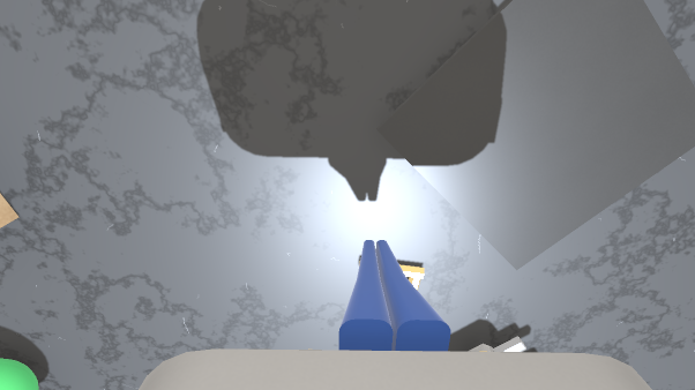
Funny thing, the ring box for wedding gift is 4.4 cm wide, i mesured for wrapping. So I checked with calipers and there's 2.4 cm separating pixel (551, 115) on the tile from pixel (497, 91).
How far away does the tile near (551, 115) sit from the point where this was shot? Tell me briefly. The camera is 13.9 cm from the tile near (551, 115).
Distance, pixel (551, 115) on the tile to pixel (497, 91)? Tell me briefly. You said it's 2.4 cm.
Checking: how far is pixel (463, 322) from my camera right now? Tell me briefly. 18.7 cm.
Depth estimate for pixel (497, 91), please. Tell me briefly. It's 13.5 cm away.
